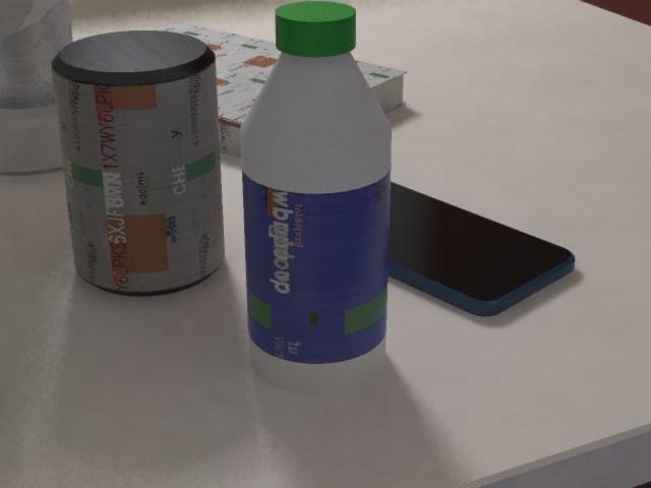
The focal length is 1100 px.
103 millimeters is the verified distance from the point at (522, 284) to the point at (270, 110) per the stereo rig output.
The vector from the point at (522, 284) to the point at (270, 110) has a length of 103 millimeters.
